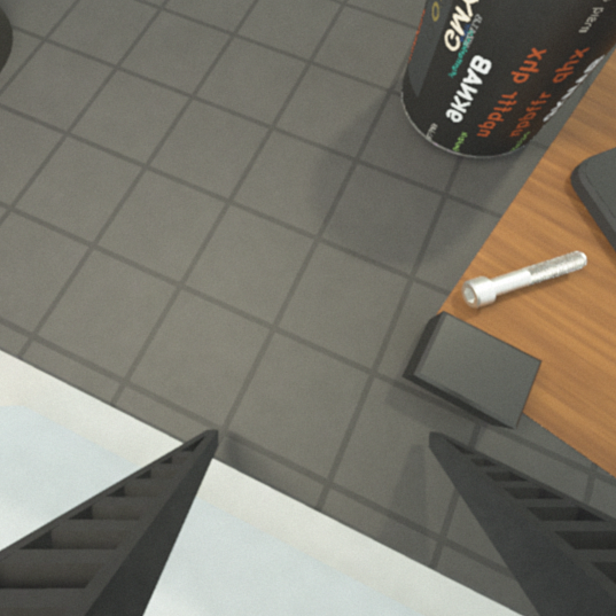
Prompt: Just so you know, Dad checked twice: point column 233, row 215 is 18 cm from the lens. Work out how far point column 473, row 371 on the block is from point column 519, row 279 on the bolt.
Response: 5.5 cm

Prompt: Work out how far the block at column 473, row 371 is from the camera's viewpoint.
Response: 13.6 cm

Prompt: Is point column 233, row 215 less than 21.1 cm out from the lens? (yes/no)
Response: yes

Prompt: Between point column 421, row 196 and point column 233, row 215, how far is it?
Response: 10.4 cm

